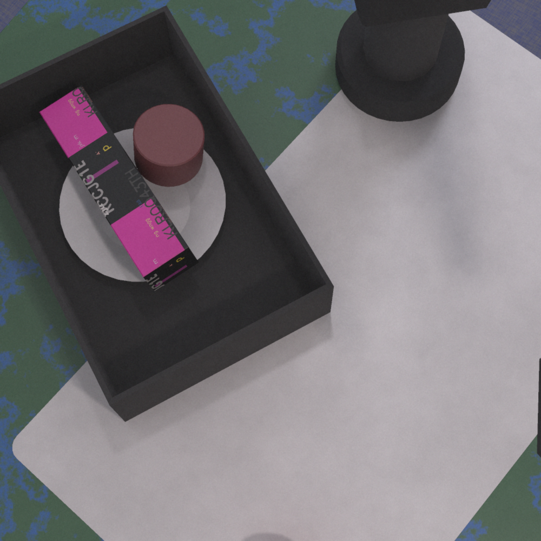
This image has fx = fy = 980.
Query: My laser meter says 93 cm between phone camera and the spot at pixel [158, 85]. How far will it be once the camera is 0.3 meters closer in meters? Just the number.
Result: 0.63
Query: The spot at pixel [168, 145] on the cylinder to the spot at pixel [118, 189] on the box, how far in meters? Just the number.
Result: 0.057
